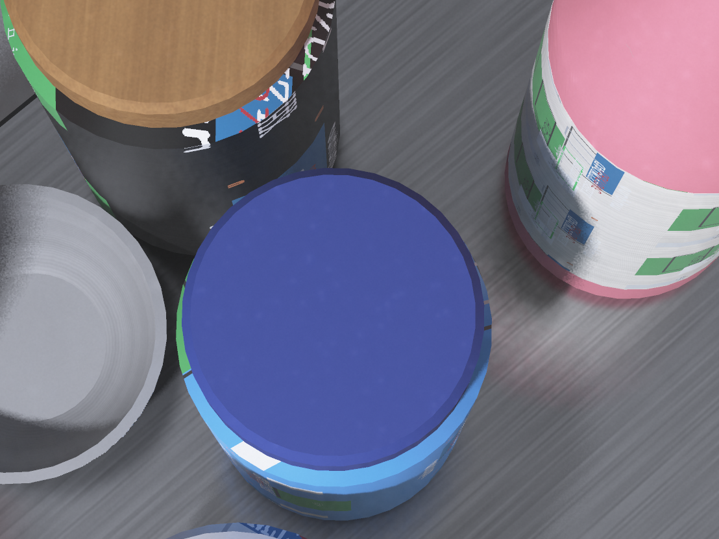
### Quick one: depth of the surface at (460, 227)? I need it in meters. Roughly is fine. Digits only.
0.57

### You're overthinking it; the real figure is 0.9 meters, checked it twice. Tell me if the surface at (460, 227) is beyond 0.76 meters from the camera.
Yes.

